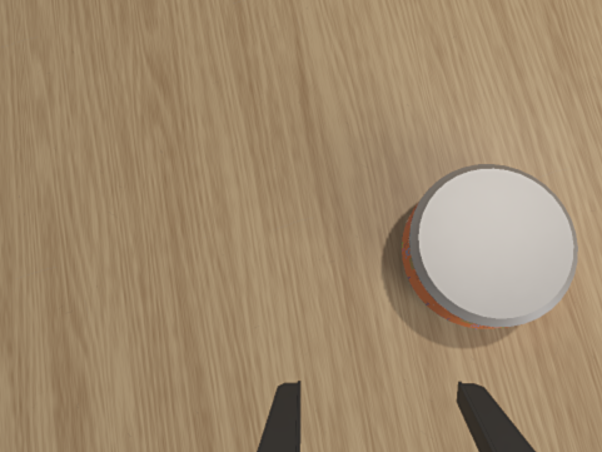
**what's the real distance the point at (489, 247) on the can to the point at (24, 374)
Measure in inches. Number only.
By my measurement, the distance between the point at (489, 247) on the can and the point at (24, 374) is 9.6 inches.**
9.6

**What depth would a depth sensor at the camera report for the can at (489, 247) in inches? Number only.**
9.9

